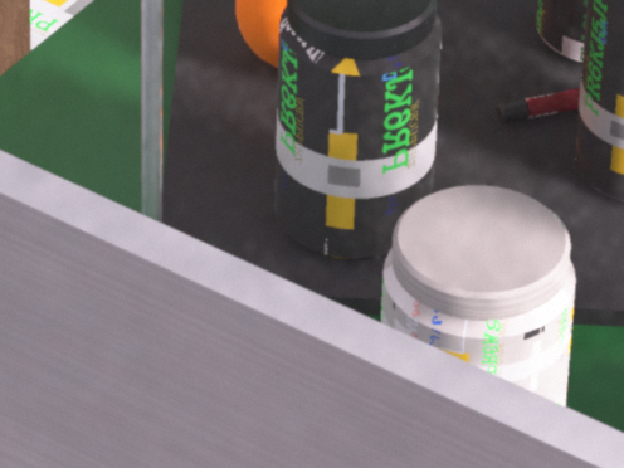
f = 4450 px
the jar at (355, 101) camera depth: 1.9 m
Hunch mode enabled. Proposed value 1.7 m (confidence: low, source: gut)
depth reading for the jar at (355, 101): 1.9 m
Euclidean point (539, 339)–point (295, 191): 0.2 m
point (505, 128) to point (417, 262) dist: 0.3 m
